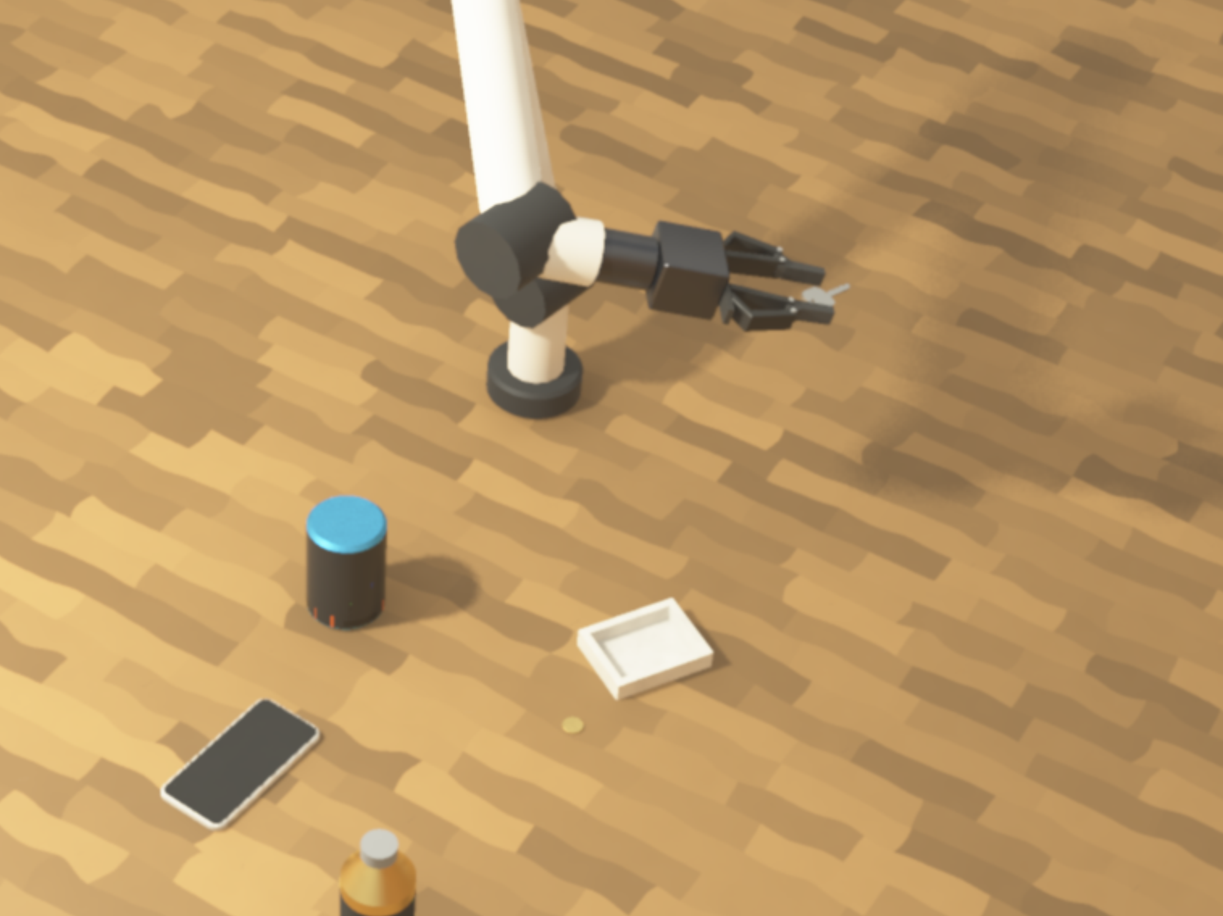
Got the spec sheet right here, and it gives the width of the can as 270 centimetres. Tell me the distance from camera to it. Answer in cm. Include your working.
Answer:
270 centimetres can't be right, so I'll go by the picture.
Physical size ≈ 7.2 cm
Opposite edges: (307, 562), (386, 562)
Apparent size = 386 - 307 = 79 px
Focal length ≈ 2650 px
Depth = focal length · physical size / apparent size = 2650 · 7.2 / 79 = 241.5 cm
